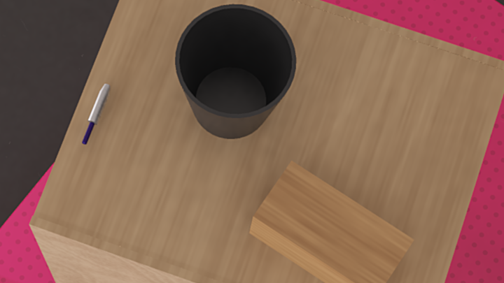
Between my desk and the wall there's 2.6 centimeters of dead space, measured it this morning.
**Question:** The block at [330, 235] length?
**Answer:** 10 centimeters

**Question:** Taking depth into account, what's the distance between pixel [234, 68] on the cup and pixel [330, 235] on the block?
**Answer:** 16 centimeters

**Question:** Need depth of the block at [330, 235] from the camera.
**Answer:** 95 centimeters

